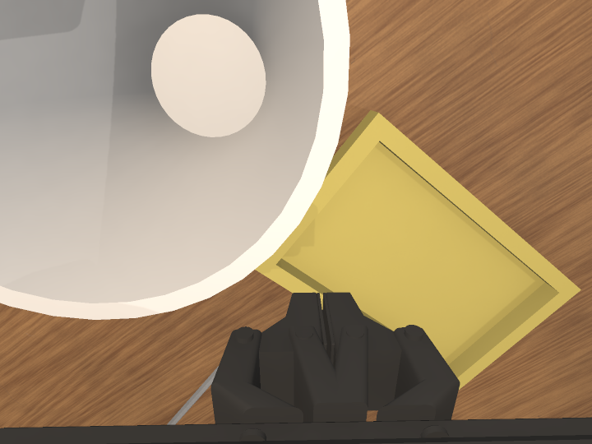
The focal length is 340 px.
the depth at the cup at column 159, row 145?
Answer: 11.1 cm.
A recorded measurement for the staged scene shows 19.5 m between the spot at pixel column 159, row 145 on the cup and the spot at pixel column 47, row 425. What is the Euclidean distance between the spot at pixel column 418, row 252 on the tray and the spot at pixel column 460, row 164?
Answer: 4.4 cm.
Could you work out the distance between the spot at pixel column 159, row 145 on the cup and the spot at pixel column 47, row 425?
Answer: It looks closer to 19.5 cm, so I'd double-check that 19.5 m.
